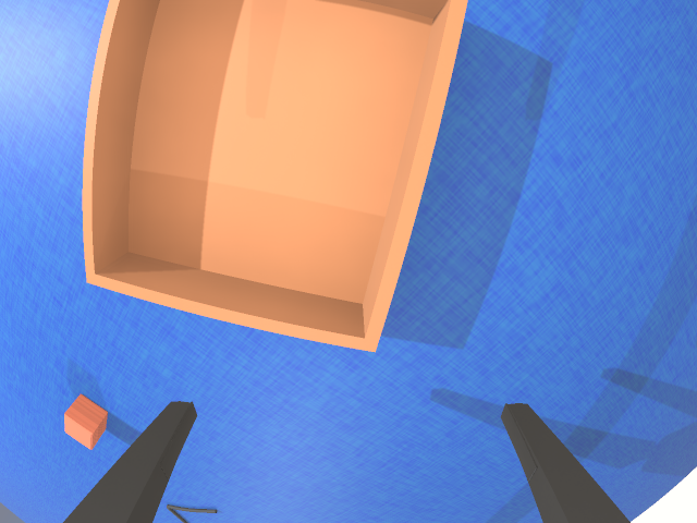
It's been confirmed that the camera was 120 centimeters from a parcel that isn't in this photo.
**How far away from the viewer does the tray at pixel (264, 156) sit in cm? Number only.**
14.5

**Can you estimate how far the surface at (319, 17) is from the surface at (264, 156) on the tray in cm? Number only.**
6.6

